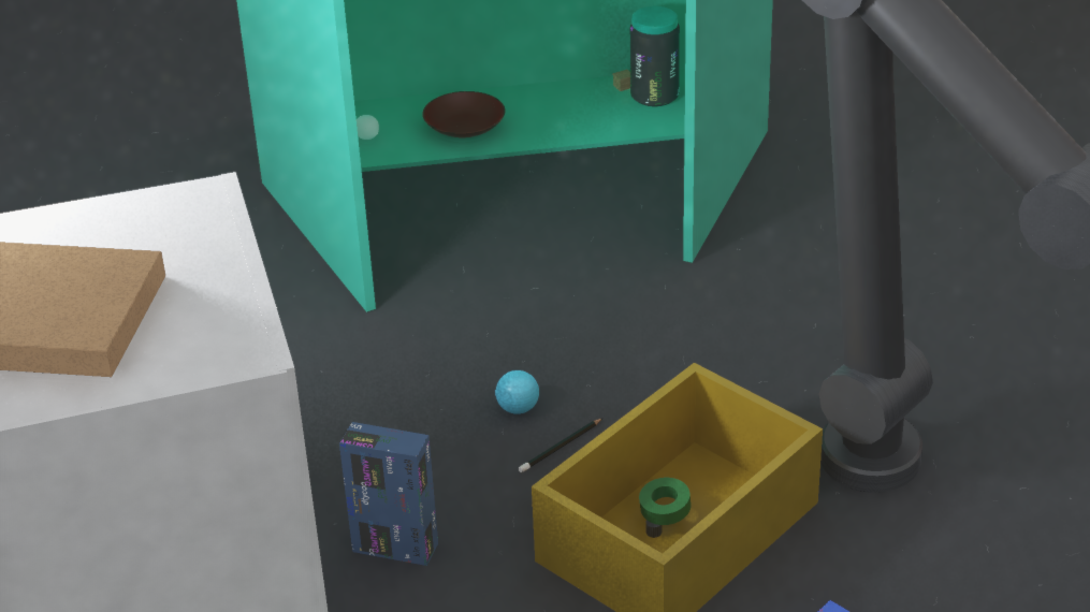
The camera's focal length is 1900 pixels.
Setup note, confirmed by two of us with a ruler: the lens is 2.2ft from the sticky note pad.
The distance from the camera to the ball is 8.1ft.
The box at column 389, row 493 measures 0.3ft across.
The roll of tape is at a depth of 7.5ft.
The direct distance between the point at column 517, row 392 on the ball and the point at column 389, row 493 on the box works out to 1ft.
